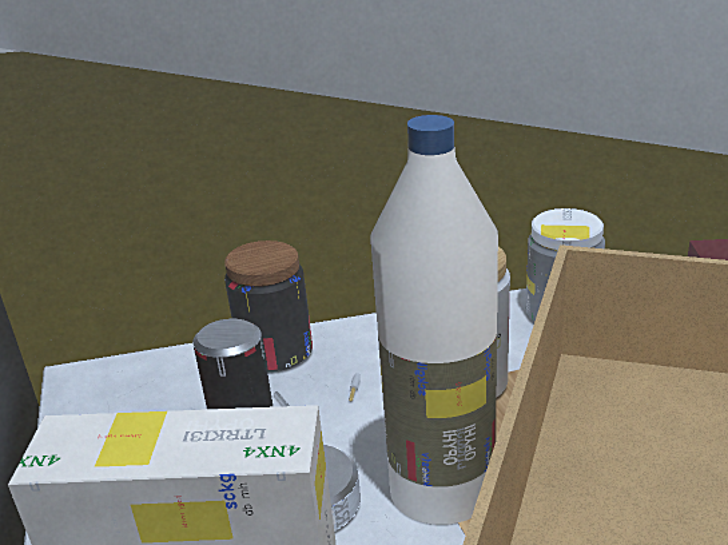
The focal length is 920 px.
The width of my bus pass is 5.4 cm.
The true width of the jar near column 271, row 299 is 7 cm.
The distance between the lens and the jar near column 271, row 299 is 87 cm.
